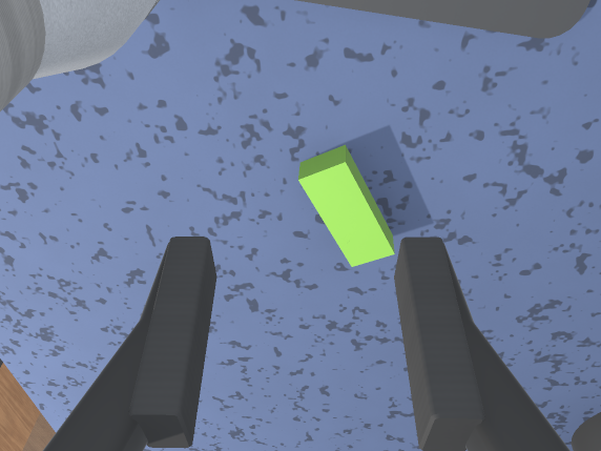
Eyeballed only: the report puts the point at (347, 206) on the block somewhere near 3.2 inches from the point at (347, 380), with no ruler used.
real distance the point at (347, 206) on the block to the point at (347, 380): 5.6 inches
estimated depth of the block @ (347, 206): 8.5 inches
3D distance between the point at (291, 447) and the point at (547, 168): 10.4 inches
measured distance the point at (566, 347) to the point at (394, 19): 8 inches
